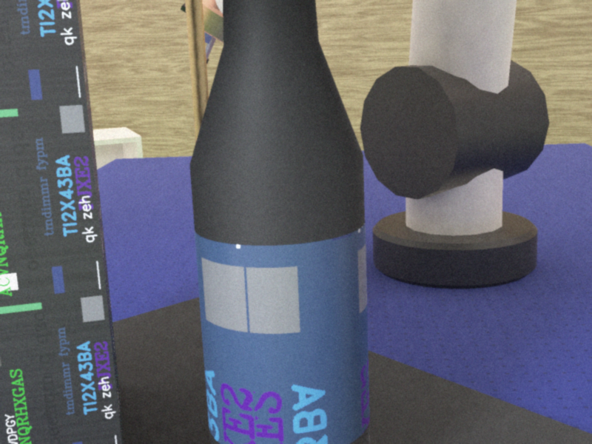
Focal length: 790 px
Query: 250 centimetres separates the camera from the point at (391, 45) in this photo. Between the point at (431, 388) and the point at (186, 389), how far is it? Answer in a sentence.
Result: A string stretched from the point at (186, 389) to the point at (431, 388) would measure 10.5 centimetres.
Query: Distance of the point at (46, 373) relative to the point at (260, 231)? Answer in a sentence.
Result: Measured in 3D, the distance from the point at (260, 231) to the point at (46, 373) is 6.6 centimetres.
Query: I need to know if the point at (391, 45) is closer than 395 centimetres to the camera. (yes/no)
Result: Yes
